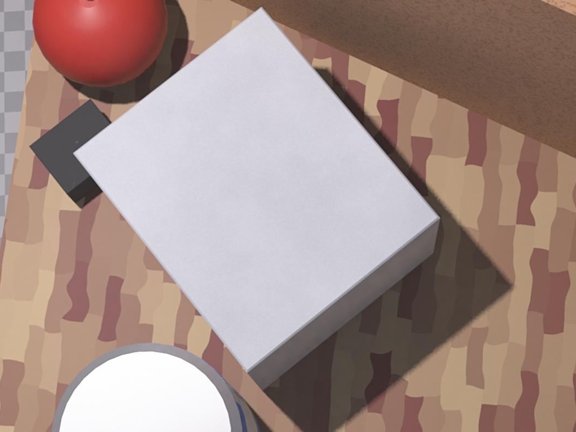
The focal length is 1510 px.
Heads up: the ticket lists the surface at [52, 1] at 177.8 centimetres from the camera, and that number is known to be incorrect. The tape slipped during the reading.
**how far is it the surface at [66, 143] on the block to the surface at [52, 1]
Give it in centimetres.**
6.6 centimetres

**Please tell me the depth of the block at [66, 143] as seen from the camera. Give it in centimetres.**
69.2 centimetres

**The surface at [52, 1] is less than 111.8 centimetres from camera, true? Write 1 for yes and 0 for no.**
1

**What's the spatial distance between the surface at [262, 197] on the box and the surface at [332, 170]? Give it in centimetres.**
3.1 centimetres

